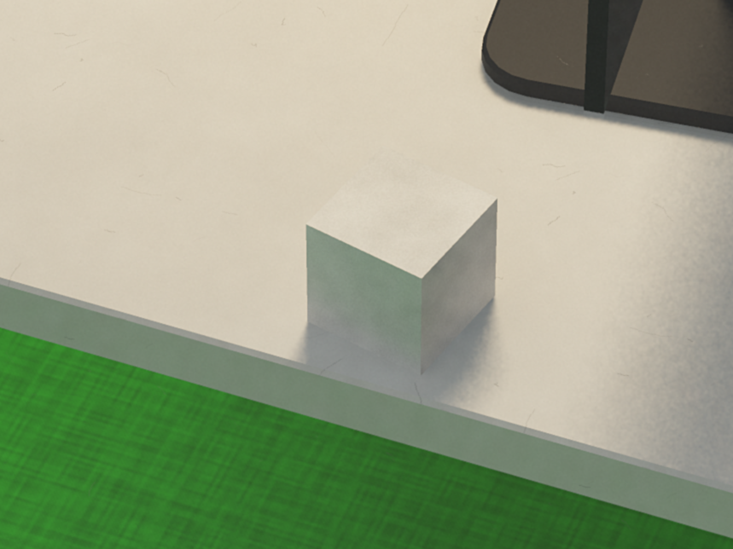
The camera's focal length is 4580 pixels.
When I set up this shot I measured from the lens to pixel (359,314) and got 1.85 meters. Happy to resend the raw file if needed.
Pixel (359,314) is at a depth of 1.85 meters.
